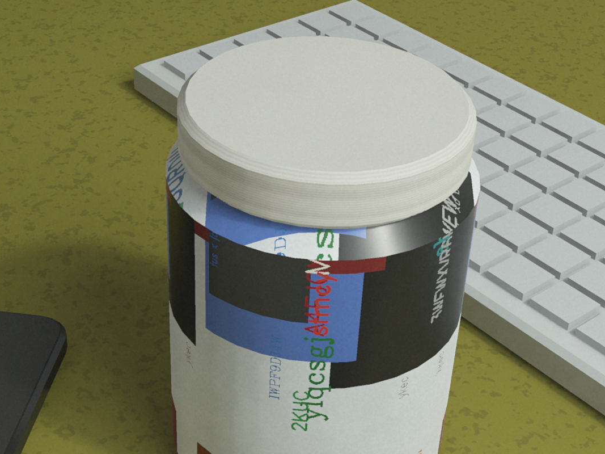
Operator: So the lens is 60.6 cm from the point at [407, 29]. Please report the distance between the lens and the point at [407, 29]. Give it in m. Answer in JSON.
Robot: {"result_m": 0.606}
